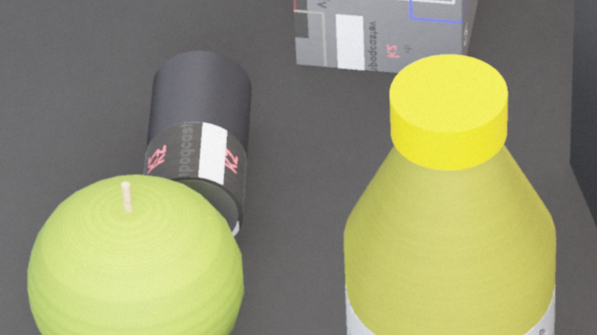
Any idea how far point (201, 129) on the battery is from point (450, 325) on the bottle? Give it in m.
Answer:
Approx. 0.2 m.
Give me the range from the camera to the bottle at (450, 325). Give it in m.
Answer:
Approx. 0.802 m.
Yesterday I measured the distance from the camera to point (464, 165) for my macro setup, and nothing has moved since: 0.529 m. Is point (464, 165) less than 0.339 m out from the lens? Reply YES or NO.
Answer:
NO.
